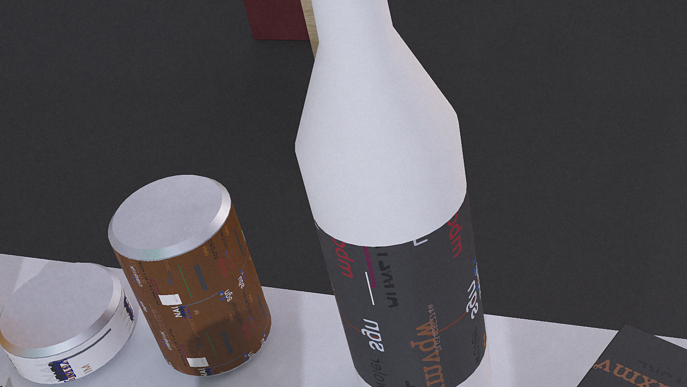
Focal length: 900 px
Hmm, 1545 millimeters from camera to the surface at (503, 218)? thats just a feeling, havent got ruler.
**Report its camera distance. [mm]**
roughly 1806 millimeters

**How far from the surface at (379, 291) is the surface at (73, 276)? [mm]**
roughly 274 millimeters

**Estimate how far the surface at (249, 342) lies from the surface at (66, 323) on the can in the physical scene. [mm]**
roughly 121 millimeters

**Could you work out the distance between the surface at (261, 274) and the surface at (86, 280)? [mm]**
roughly 1211 millimeters

